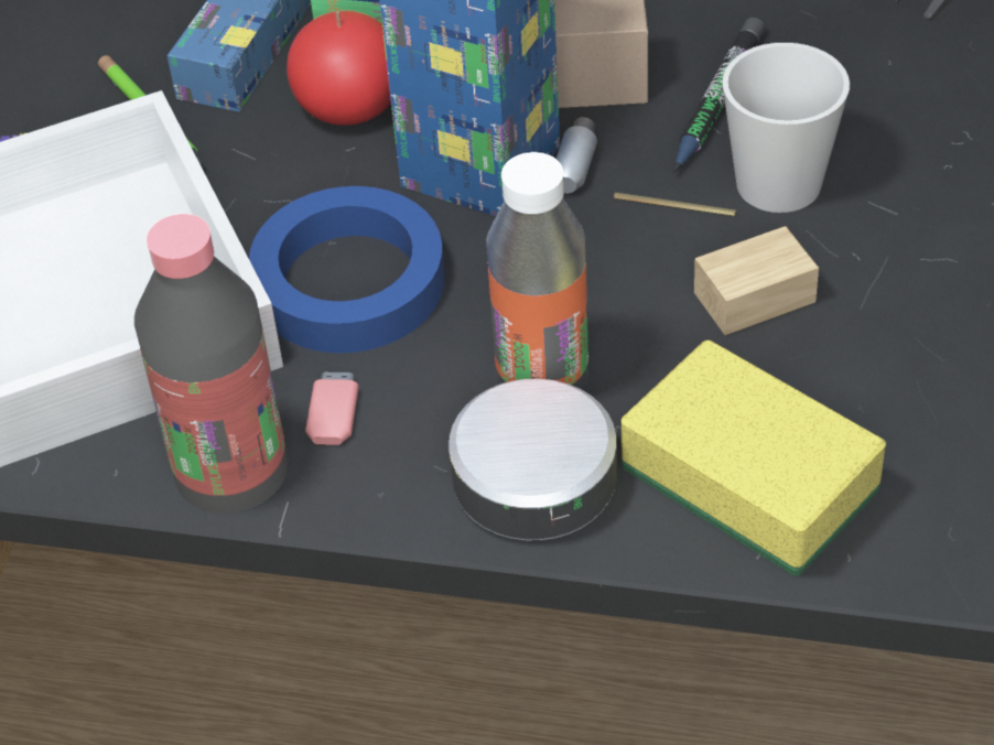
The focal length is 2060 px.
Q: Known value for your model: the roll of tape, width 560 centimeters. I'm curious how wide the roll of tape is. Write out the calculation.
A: 560 centimeters can't be right, so I'll go by the picture.
Depth ≈ 114.9 cm
Opposite edges: (268, 299), (439, 234)
Apparent size = √((439 − 268)² + (299 − 234)²) = 183 px
Actual size = depth × apparent size ÷ focal length = 114.9 × 183 ÷ 2060 = 10.2 cm
